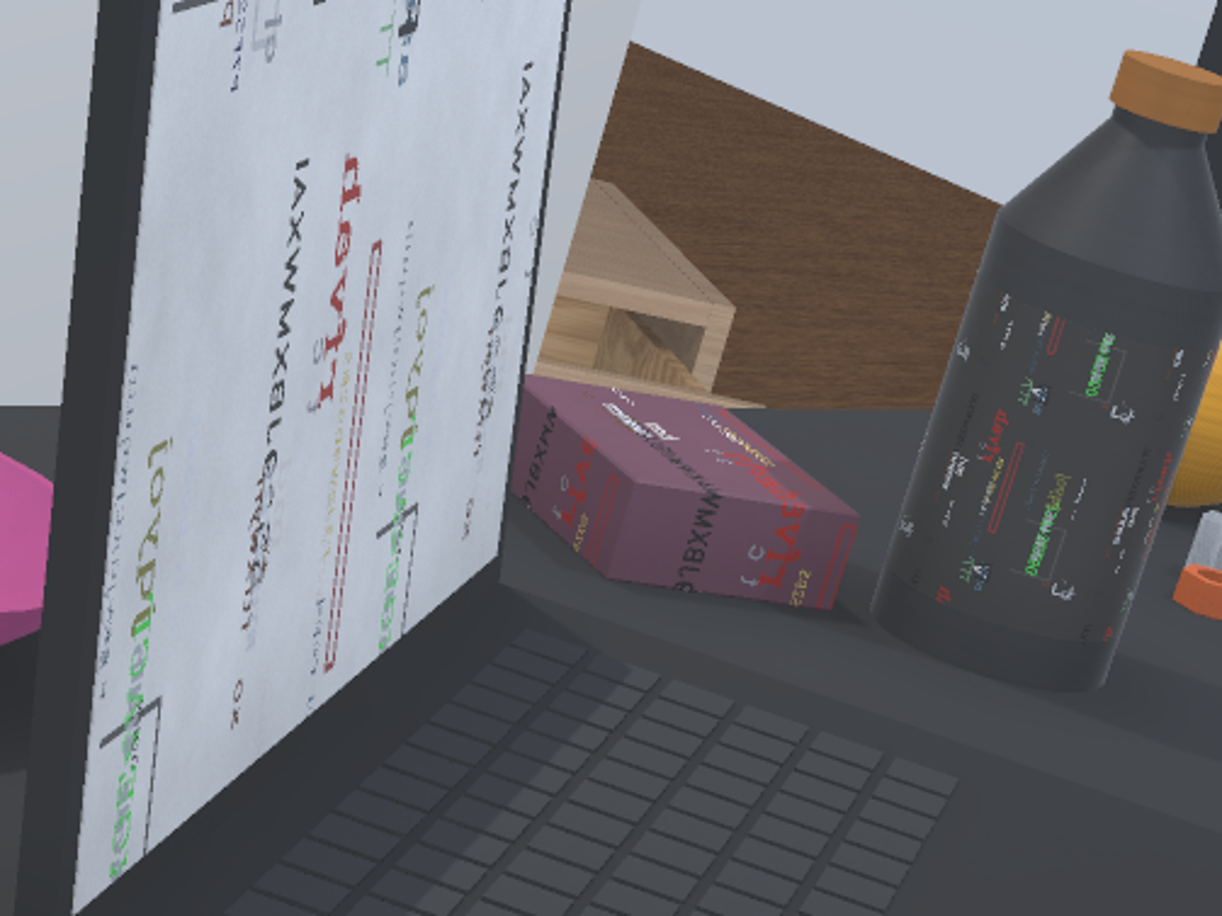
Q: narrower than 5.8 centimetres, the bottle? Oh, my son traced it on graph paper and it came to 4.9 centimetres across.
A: yes
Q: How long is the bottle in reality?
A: 12.5 centimetres end to end.
